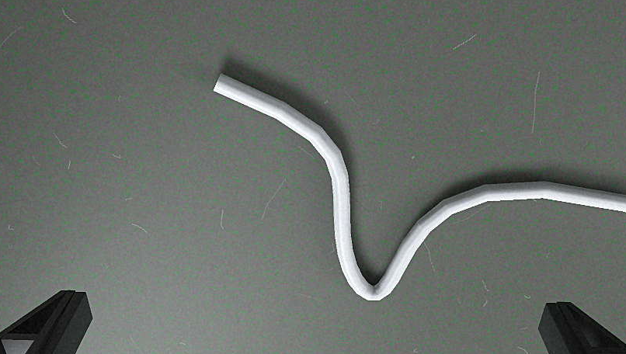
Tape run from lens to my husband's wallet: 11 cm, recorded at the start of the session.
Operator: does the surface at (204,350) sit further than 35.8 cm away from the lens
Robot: no
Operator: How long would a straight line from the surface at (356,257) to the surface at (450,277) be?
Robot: 4.4 cm
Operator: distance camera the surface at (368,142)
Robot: 21.5 cm
